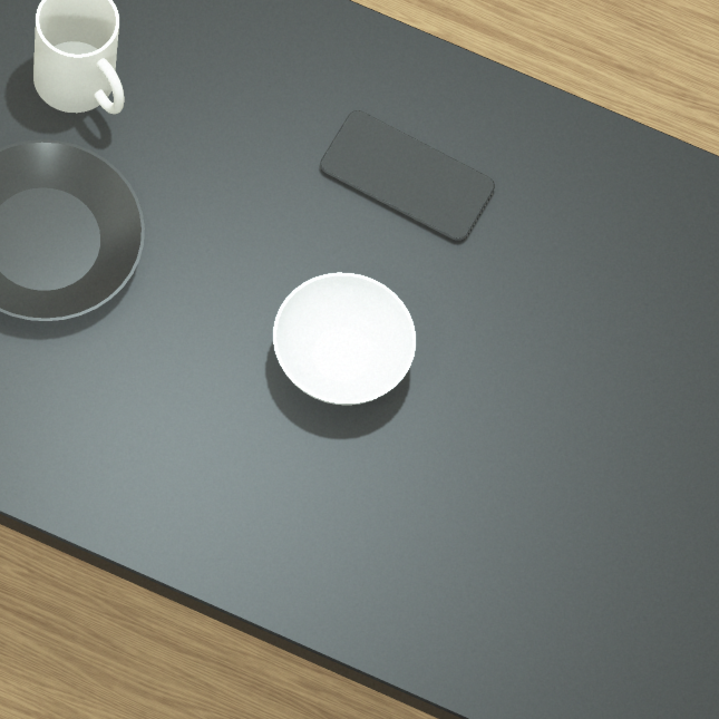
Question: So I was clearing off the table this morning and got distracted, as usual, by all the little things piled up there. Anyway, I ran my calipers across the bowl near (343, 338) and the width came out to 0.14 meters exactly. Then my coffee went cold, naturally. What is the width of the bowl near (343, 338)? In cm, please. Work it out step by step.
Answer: Real size ≈ 14.0 cm (from the question)
There's nothing to calculate: the width is 14.0 cm.
